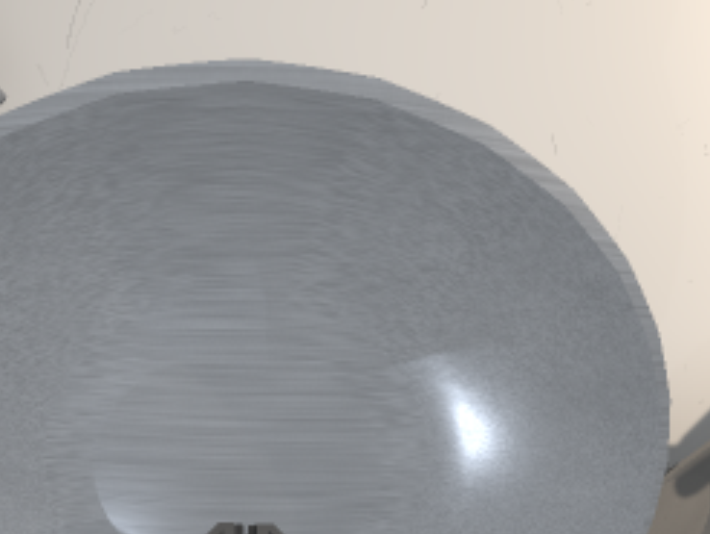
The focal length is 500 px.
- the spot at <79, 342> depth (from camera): 4 inches
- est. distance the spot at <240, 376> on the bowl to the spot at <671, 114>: 6 inches
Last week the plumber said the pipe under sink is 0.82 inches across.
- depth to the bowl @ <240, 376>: 5 inches
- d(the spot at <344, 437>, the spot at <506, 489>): 2 inches
